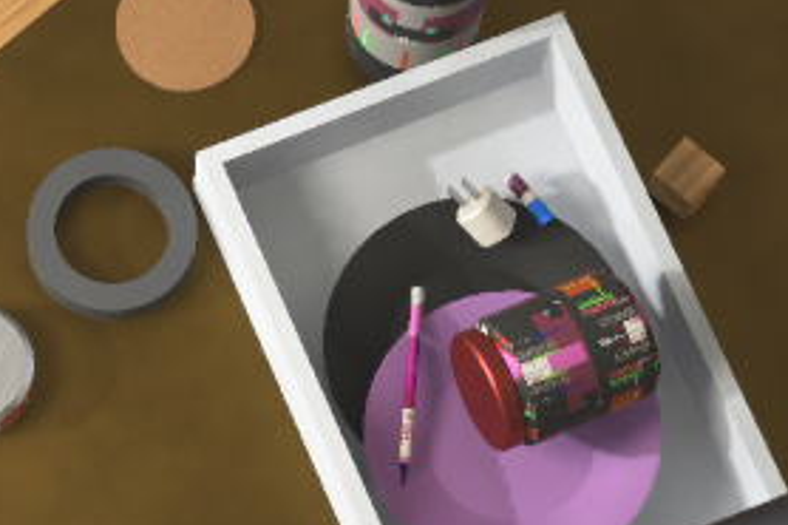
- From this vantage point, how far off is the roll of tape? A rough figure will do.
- 8 ft
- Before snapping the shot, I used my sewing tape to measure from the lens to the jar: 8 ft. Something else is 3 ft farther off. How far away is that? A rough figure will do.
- 11 ft
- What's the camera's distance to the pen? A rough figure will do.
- 8 ft
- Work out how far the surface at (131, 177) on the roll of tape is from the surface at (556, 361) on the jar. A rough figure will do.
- 1 ft
